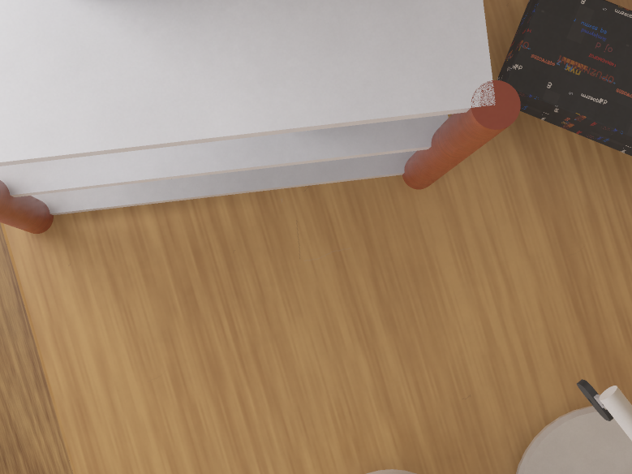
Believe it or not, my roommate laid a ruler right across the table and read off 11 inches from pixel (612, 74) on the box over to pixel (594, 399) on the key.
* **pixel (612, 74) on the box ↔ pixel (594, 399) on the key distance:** 11 inches
